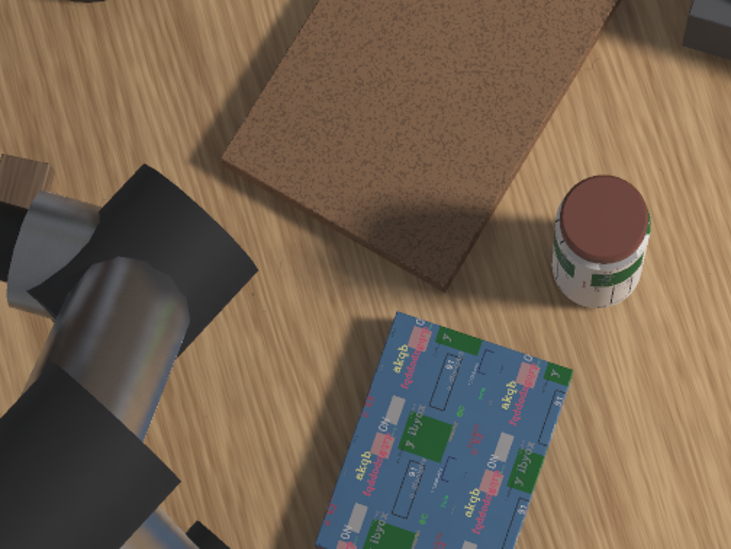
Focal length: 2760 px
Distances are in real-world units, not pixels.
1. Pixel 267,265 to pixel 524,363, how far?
0.2 m
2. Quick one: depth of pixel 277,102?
1.97 m
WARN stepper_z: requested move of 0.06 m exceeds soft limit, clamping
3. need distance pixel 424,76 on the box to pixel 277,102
0.11 m
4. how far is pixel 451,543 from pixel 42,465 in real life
0.55 m
